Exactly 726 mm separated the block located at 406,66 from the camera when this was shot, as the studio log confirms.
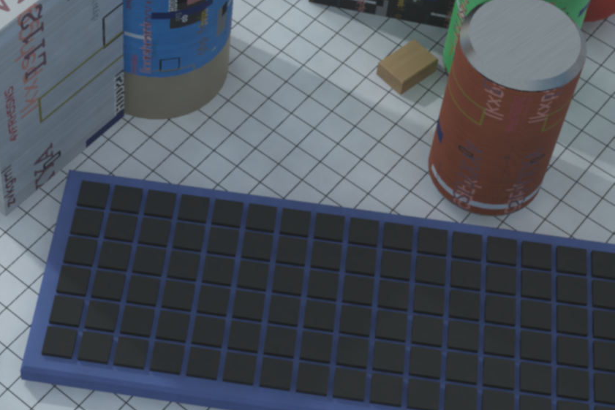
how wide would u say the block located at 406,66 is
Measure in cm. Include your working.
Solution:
Depth ≈ 72.6 cm (from the question)
Edges: (384, 81), (429, 52)
Size in pixels = sqrt((429 - 384)^2 + (81 - 52)^2) = 54 px
Focal length ≈ 1530 px
Physical size = depth * size in pixels / focal length = 72.6 * 54 / 1530 = 2.6 cm
